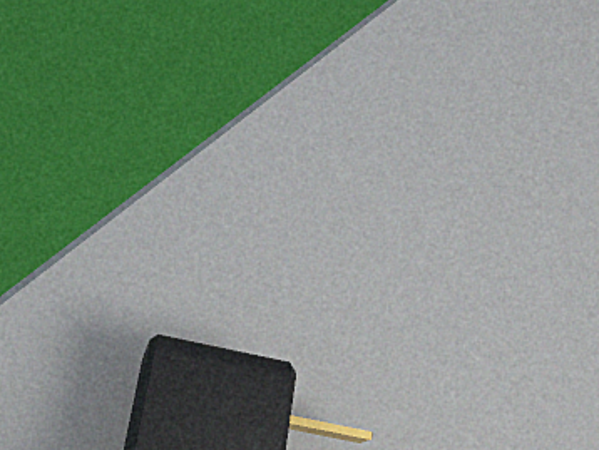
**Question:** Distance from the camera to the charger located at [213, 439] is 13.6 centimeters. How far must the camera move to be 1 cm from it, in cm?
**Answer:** 12.6 cm.

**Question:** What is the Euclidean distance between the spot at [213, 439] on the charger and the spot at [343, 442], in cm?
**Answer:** Roughly 3.7 cm.

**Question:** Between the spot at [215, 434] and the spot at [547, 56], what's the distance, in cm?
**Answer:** Roughly 13.3 cm.

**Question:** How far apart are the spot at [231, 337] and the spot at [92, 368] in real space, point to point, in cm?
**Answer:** Roughly 2.9 cm.

